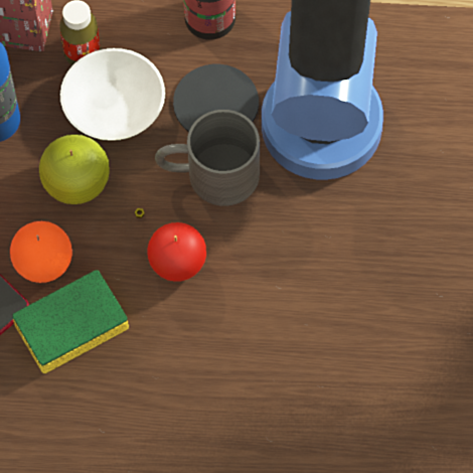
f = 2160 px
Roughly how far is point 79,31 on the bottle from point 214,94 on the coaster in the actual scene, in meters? approximately 0.17 metres
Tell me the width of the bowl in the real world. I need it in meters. approximately 0.11 metres
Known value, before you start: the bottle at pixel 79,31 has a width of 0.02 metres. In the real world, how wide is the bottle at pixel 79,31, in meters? 0.02 metres
